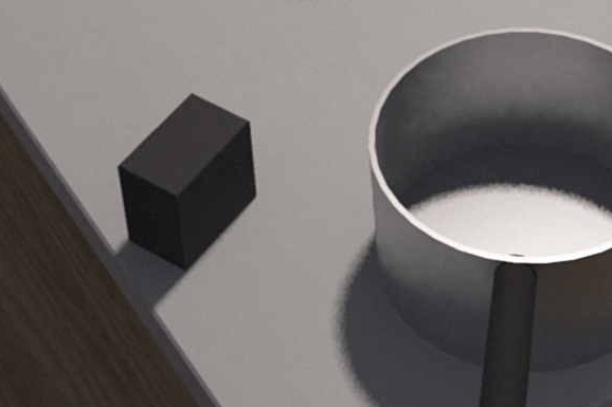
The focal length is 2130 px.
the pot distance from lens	1.233 metres
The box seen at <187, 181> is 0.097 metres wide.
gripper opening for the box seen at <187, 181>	0.097 metres
